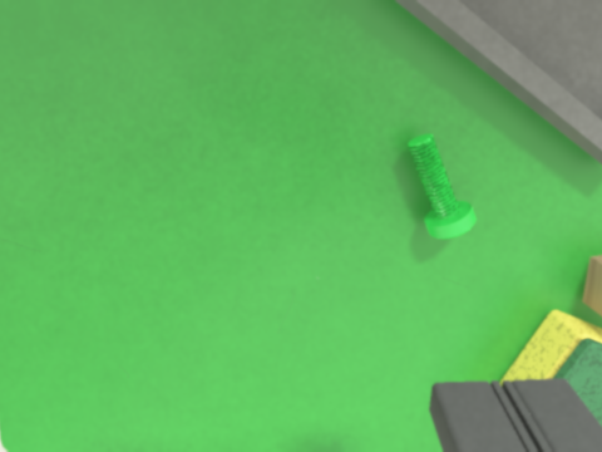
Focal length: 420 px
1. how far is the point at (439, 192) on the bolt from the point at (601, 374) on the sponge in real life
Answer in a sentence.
It comes to 4.4 inches.
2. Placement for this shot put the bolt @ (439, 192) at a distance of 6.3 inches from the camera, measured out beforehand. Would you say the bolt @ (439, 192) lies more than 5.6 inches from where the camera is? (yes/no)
Yes.
